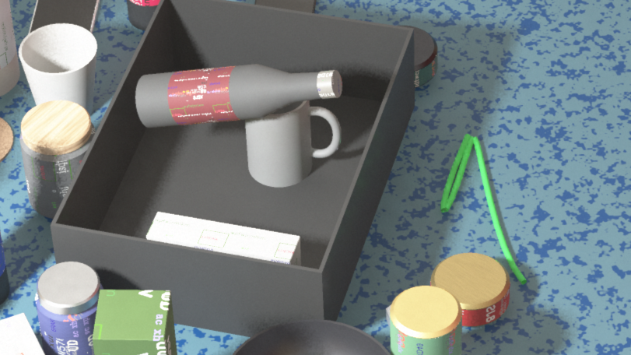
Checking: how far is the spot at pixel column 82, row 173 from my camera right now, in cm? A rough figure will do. 280
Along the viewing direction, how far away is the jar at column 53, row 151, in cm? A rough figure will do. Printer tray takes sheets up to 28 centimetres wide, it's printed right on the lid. 284
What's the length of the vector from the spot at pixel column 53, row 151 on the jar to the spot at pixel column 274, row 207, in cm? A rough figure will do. 26
